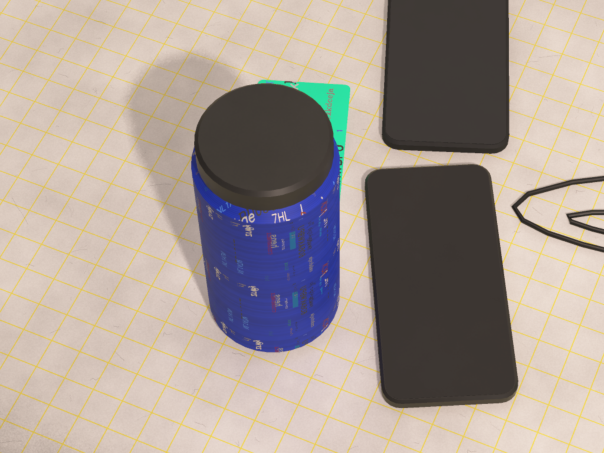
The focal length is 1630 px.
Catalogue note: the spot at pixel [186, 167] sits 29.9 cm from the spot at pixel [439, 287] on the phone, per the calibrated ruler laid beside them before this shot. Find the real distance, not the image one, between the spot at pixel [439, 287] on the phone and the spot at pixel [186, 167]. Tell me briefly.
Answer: 29.9 cm
